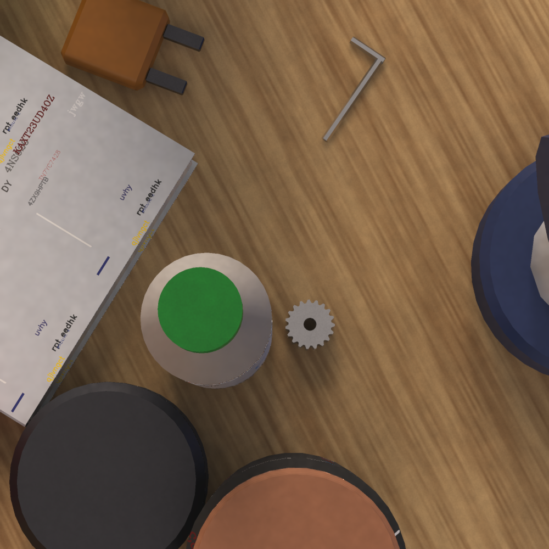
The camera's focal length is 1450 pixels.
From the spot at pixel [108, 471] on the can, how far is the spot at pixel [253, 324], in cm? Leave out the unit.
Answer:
12.2
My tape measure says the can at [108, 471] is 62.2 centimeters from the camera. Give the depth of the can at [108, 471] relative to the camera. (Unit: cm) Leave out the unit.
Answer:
62.2
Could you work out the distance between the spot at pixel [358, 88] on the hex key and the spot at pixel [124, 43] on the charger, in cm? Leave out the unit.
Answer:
11
